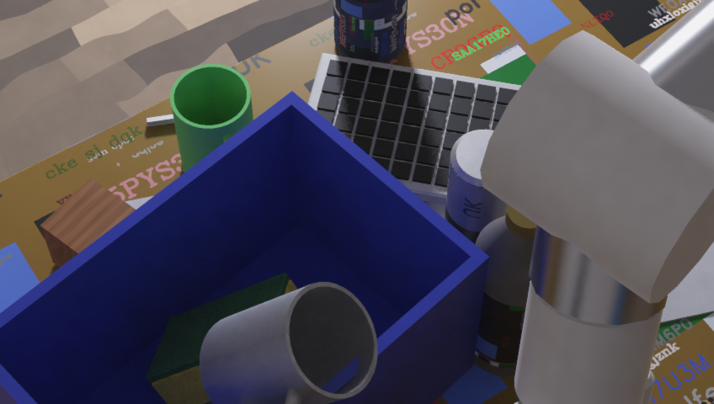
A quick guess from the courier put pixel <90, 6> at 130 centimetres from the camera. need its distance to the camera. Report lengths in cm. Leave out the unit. 217.7
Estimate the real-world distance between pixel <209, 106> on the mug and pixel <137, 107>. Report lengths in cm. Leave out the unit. 86.9
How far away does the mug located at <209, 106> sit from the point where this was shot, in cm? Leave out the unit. 122.9
